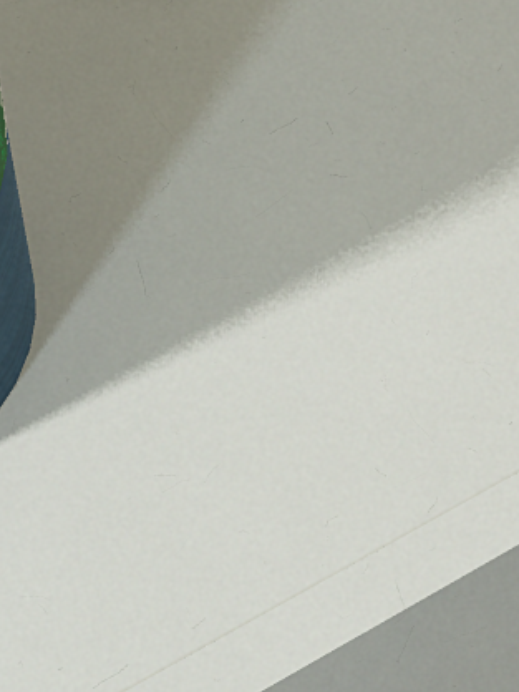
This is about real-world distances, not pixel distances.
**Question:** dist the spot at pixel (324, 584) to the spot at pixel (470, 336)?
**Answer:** 57 mm

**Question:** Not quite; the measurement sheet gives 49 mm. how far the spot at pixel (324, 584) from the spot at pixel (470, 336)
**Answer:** 49 mm

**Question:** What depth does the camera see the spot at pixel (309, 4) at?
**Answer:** 368 mm

